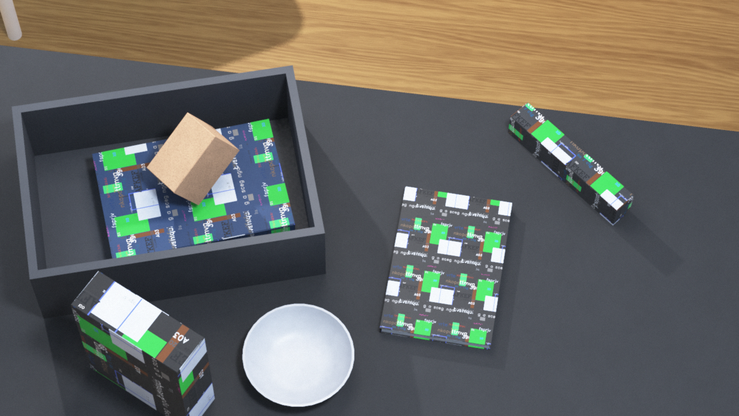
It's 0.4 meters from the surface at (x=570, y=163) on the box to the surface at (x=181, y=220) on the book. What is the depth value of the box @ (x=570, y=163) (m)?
1.84
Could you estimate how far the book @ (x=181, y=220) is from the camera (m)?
1.81
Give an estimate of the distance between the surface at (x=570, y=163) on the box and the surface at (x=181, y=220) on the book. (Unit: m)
0.4
